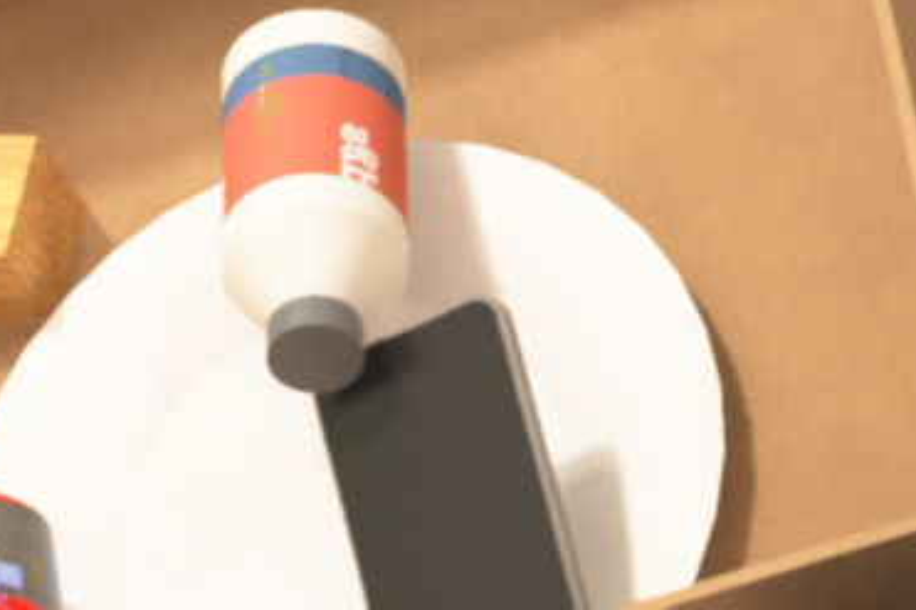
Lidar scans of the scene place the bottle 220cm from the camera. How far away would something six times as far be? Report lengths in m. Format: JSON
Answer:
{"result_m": 13.2}
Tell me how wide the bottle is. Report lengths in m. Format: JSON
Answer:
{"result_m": 0.06}
